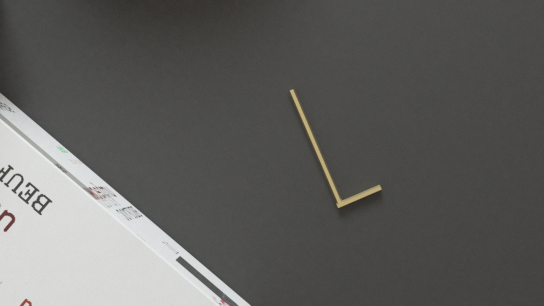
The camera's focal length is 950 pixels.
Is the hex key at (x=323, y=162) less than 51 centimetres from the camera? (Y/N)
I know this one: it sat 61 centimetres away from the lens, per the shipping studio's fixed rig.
N

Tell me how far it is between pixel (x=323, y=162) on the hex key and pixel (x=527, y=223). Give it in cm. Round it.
14 centimetres

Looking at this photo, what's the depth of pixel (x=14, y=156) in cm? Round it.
52 centimetres

